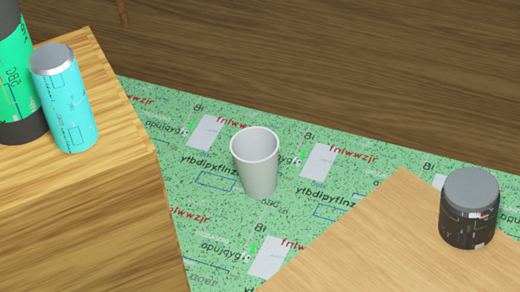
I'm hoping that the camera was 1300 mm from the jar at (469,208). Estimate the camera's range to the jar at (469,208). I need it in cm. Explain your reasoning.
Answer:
True size ≈ 8.7 cm
Edges: (439, 204), (498, 211)
Apparent size = √((498 - 439)² + (211 - 204)²) = 59 px
Focal length ≈ 980 px
Depth = focal length · true size / apparent size = 980 · 8.7 / 59 = 144.5 cm
